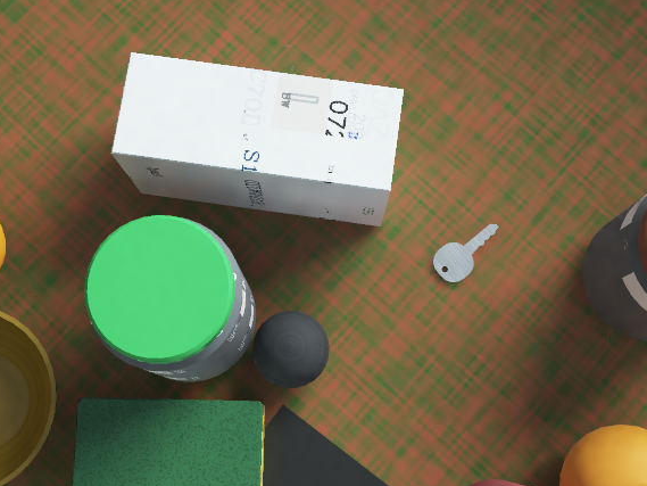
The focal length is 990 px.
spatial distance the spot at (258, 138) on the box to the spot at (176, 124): 48mm.
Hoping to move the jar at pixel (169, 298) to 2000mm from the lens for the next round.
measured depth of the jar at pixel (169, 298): 513mm.
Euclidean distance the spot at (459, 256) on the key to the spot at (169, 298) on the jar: 221mm.
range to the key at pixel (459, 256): 653mm.
